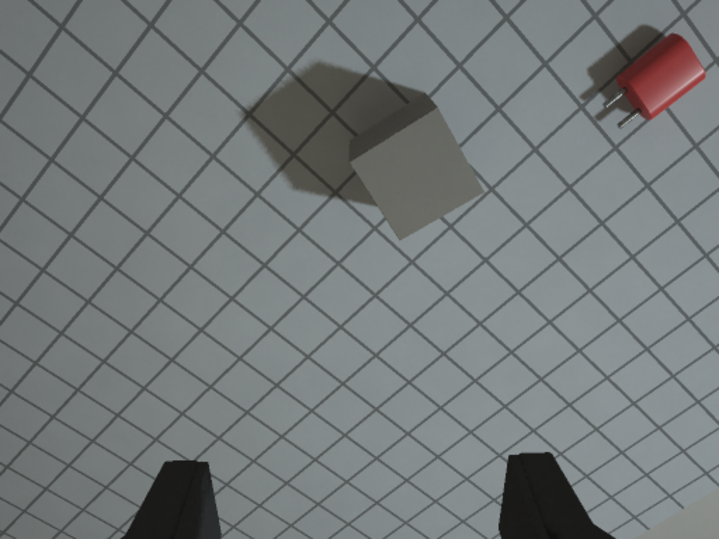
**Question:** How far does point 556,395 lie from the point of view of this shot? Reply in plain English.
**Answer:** Point 556,395 sits about 50.5 cm away.

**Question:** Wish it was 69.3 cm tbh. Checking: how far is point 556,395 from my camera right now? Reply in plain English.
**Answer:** It's about 50.5 cm away.

